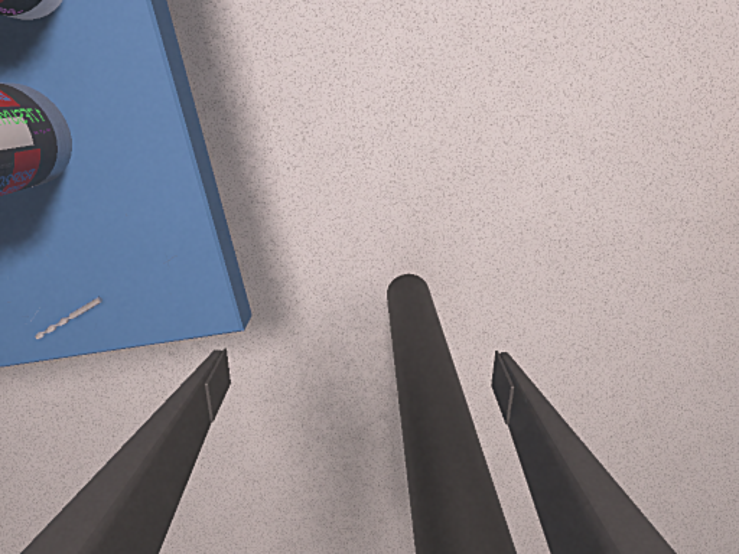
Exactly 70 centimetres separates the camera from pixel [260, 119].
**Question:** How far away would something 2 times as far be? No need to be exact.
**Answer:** 140 centimetres

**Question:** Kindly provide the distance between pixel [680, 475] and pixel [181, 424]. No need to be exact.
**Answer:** 112 centimetres

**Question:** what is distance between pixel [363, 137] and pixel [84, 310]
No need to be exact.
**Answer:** 53 centimetres

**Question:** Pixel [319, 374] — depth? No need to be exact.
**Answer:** 85 centimetres

